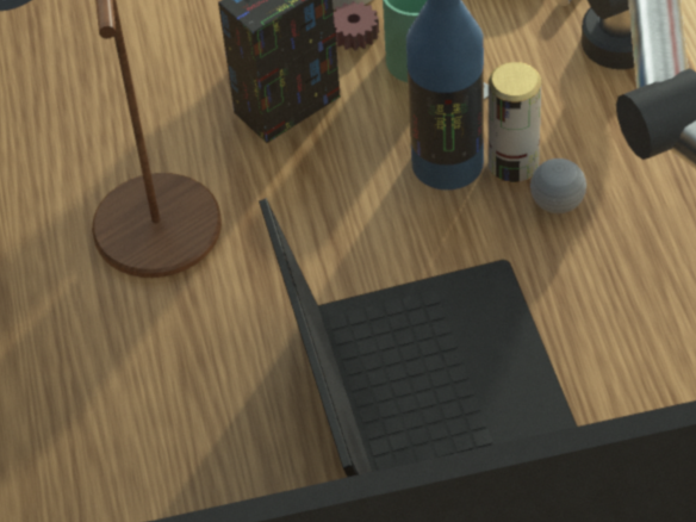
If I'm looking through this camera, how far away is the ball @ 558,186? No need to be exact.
Approximately 2 meters

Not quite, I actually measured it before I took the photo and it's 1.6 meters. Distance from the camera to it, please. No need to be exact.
1.6 meters

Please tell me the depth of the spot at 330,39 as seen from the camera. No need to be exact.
Approximately 1.7 meters

